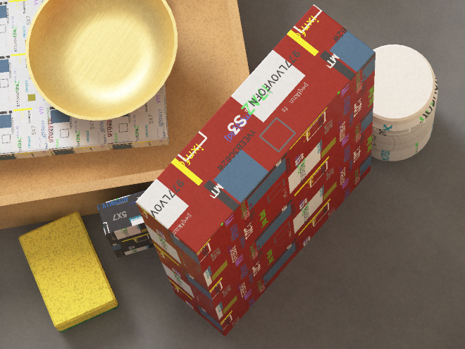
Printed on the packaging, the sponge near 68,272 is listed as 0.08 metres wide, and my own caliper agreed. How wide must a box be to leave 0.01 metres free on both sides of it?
That comes to 0.1 metres.
